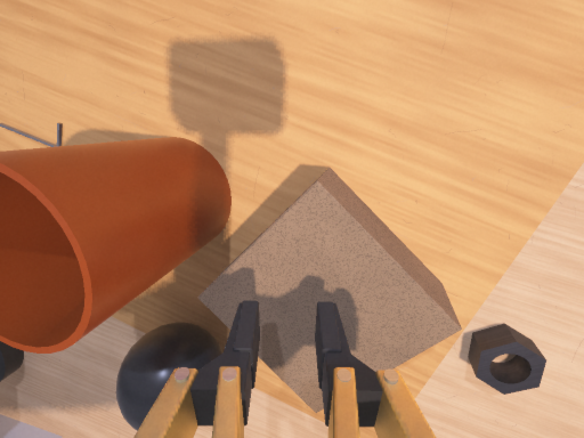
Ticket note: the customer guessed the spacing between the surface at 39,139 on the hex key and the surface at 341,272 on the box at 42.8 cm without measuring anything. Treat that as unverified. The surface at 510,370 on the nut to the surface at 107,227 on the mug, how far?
From the surface at 510,370 on the nut to the surface at 107,227 on the mug it is 22.8 cm.
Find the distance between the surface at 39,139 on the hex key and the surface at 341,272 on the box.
The vector from the surface at 39,139 on the hex key to the surface at 341,272 on the box has a length of 23.4 cm.
